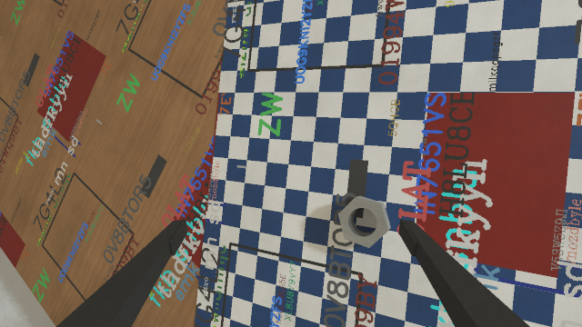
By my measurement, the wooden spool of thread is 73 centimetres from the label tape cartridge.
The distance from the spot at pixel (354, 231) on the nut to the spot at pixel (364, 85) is 11.3 centimetres.
